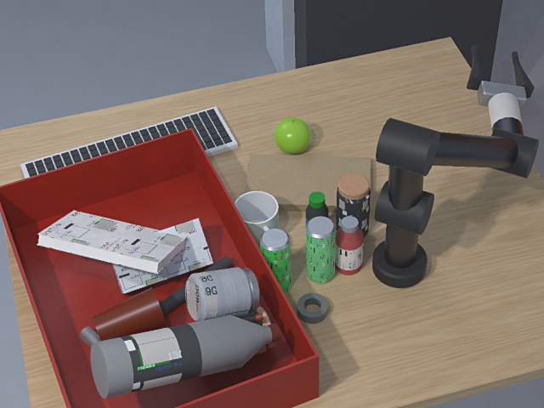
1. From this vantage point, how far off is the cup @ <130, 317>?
~6 ft
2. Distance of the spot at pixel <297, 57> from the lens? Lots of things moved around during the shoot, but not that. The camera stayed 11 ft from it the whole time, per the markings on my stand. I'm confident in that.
11 ft
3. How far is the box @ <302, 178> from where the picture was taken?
~7.3 ft
